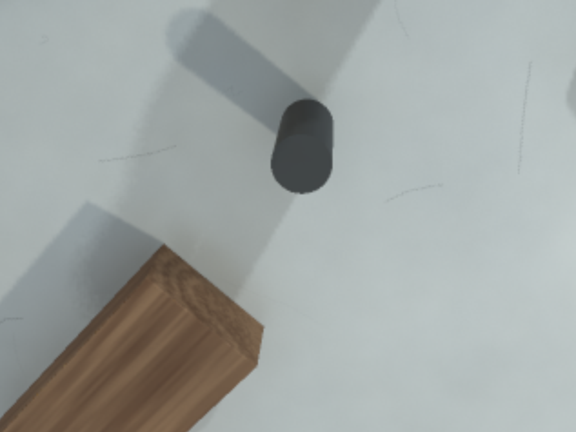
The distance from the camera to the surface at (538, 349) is 0.348 metres.
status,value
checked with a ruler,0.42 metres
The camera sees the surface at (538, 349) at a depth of 0.42 metres.
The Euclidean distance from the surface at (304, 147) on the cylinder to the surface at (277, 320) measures 0.124 metres.
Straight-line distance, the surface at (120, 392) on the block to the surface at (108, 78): 0.146 metres.
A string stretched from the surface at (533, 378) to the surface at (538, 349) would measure 0.017 metres.
